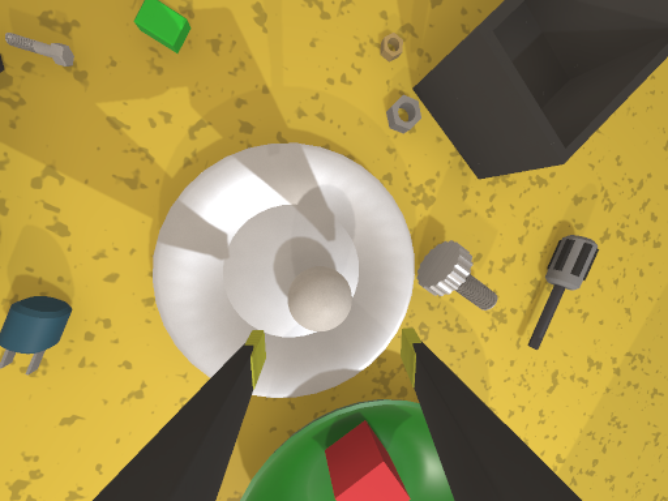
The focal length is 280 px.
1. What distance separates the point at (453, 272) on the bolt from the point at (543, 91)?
16.2 centimetres
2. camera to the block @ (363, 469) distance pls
18 centimetres
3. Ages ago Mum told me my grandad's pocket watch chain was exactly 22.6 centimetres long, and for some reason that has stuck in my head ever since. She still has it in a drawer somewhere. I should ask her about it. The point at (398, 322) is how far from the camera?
19.6 centimetres
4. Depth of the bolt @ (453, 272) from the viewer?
17.7 centimetres
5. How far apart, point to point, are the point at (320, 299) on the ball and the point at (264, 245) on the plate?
5.6 centimetres
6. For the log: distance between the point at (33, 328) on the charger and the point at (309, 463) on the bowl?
19.3 centimetres
